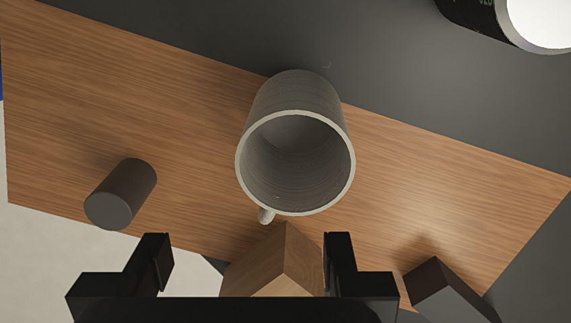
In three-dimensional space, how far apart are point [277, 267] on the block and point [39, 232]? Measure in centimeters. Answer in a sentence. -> I'd say 125.4 centimeters.
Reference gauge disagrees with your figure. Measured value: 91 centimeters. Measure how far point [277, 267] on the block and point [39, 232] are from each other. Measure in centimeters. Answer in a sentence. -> I get 91 centimeters.
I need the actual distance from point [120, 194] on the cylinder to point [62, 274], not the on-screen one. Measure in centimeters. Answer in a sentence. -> It comes to 94.6 centimeters.
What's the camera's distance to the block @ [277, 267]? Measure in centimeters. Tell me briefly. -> 24.1 centimeters.
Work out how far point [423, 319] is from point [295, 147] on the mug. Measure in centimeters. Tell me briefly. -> Straight line: 20.5 centimeters.
